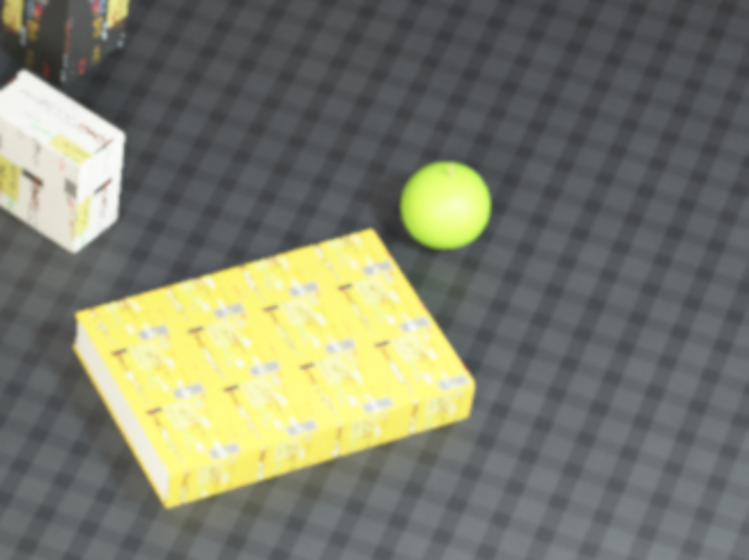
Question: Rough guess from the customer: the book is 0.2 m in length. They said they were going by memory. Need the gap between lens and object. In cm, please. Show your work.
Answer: Physical size ≈ 23.9 cm
Endpoints: (113, 413), (428, 318)
Size in pixels = √((428 − 113)² + (413 − 318)²) = 329 px
Focal length ≈ 3740 px
Distance from the camera = focal length × physical size / size in pixels = 3740 × 23.9 / 329 = 271.7 cm
